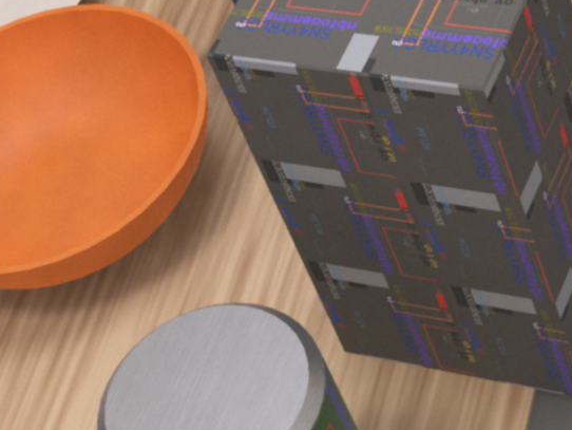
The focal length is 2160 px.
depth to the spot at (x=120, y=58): 903 millimetres
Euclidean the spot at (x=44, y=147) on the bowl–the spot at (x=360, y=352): 191 millimetres
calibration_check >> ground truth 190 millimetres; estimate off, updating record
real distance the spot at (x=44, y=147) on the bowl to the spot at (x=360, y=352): 190 millimetres
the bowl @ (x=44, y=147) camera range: 906 millimetres
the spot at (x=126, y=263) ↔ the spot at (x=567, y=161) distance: 223 millimetres
